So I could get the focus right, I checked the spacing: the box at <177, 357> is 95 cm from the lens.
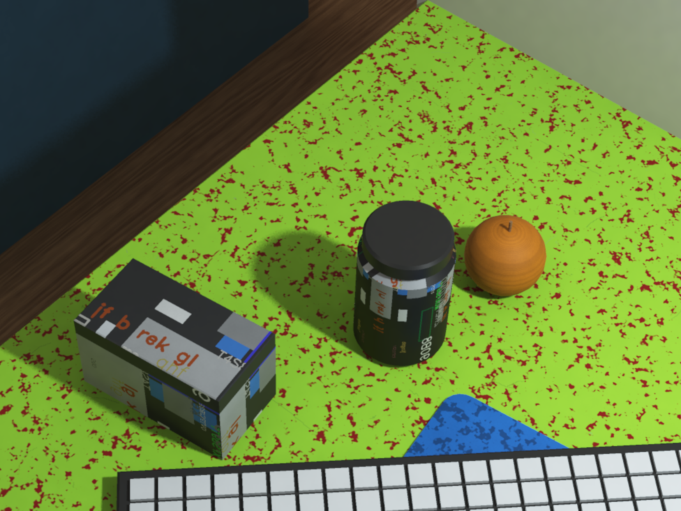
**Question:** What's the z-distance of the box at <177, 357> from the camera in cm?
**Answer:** 95 cm.

